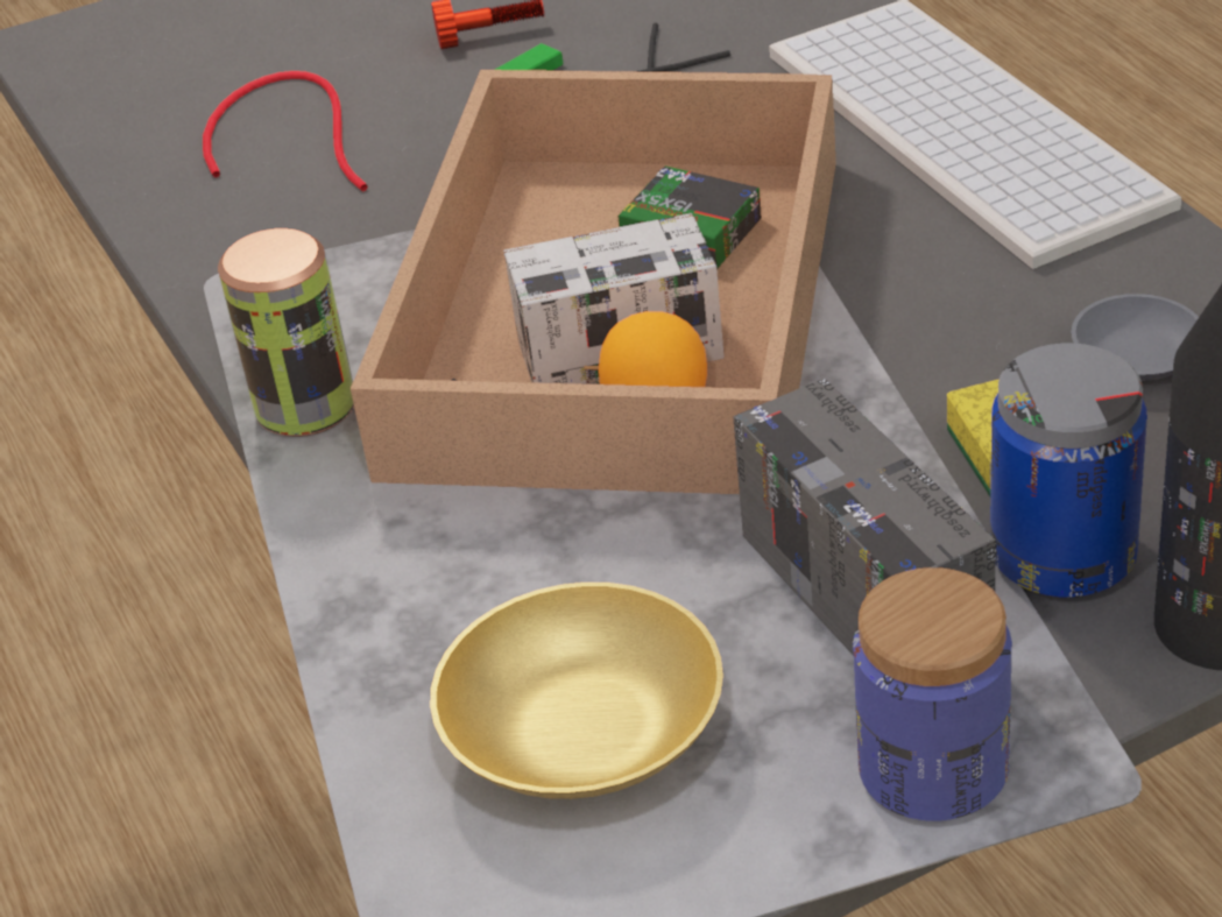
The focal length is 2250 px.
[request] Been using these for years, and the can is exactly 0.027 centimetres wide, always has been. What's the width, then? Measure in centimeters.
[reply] Roughly 7 centimetres. The 0.027 centimetres figure must have the wrong number or unit.
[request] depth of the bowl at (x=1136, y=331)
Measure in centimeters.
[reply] 150 centimetres
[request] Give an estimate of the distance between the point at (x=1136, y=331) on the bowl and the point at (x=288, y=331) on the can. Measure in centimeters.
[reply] 55 centimetres
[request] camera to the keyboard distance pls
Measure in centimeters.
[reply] 167 centimetres
